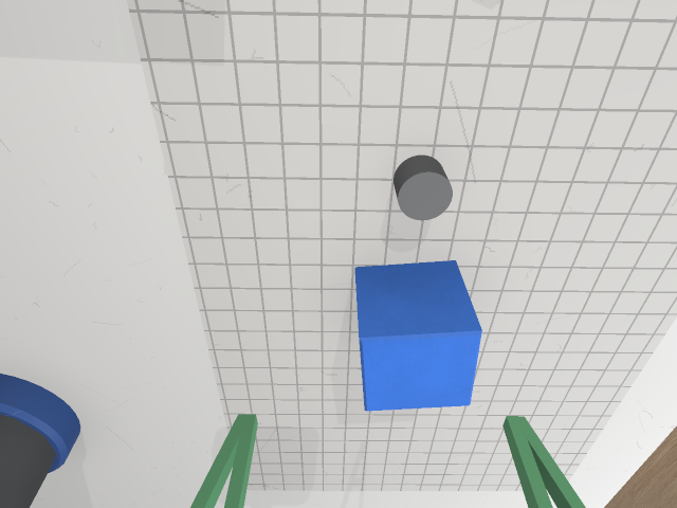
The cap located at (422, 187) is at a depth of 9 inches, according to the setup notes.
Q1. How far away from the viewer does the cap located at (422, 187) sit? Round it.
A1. 9 inches.

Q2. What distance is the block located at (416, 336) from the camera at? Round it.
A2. Around 9 inches.

